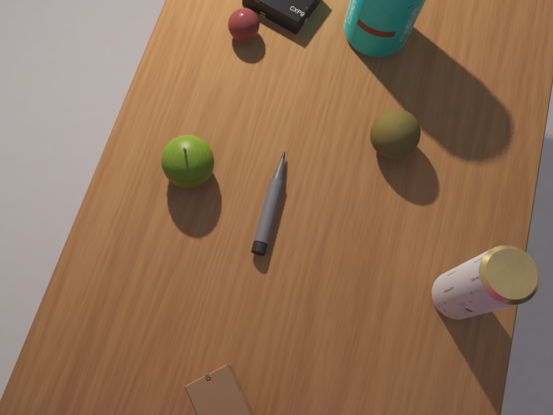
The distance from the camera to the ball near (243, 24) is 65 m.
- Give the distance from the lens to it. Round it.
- It looks closer to 65 centimetres, so I'd double-check that 65 m.
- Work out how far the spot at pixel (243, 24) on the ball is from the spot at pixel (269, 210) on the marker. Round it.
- Approximately 23 centimetres
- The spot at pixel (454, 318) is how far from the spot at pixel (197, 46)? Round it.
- Approximately 45 centimetres
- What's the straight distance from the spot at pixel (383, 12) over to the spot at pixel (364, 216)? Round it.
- Approximately 23 centimetres
